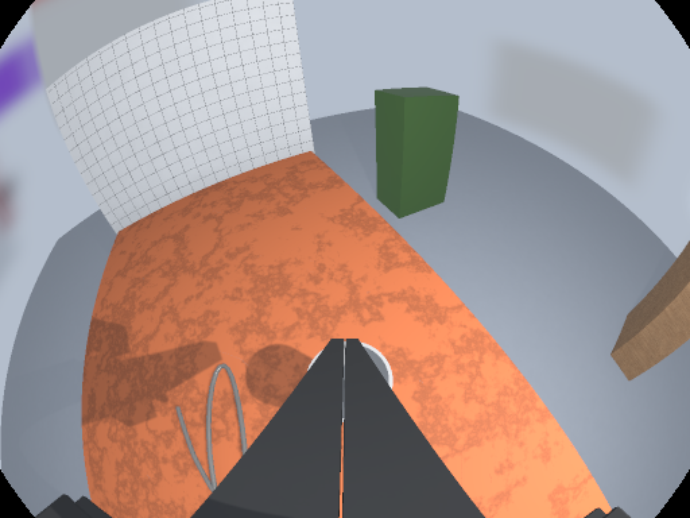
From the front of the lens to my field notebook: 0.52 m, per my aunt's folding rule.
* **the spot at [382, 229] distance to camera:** 0.45 m.
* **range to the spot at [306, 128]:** 0.68 m.
